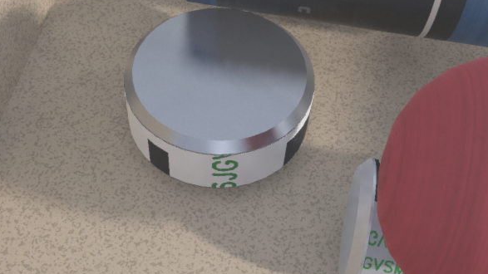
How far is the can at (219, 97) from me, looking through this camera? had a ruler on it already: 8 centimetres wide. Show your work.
True size ~ 8.0 cm (your figure)
Edge pixels: (125, 97), (313, 97)
Size in the image = 313 - 125 = 188 px
Focal length ~ 710 px
Distance = focal length * true size / size in the image = 710 * 8.0 / 188 = 30.2 cm
